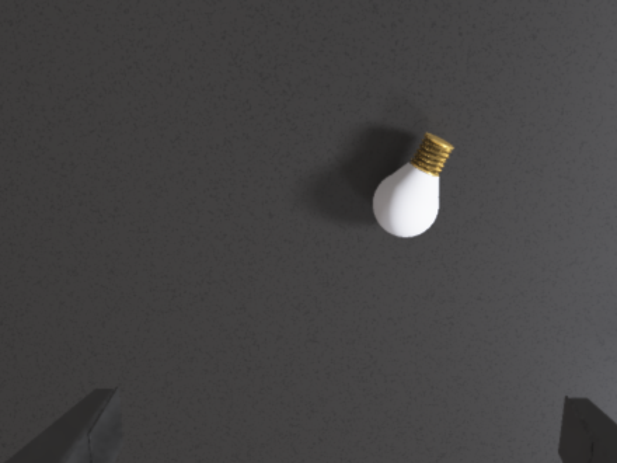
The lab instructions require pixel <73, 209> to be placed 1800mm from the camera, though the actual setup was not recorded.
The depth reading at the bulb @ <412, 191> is 308mm.
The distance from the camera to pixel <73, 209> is 350mm.
